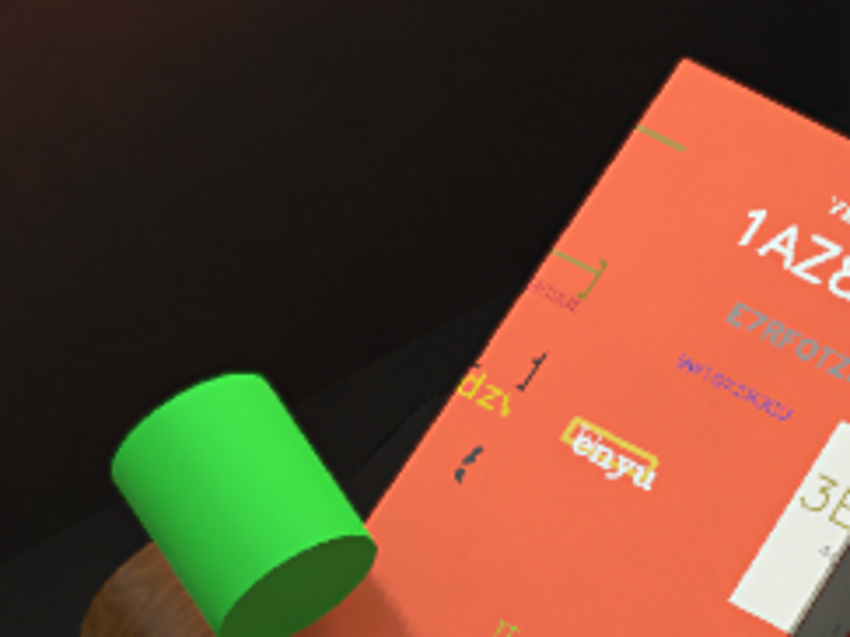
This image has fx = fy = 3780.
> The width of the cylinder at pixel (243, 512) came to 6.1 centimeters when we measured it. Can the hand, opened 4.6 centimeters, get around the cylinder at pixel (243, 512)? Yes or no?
No
